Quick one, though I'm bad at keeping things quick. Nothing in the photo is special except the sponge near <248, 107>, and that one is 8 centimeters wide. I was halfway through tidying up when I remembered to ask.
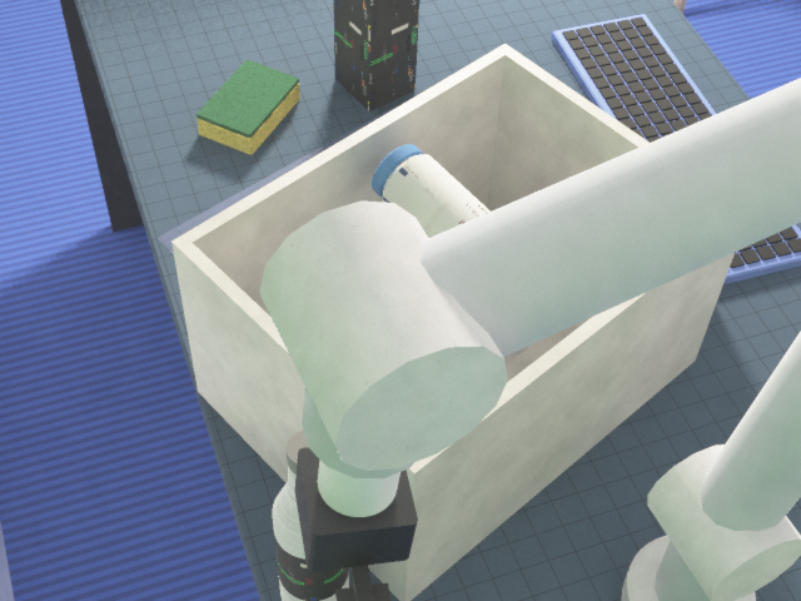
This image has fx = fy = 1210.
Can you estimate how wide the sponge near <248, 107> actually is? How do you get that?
Physical size ≈ 8.0 cm (given)
Answer: 8.0 cm
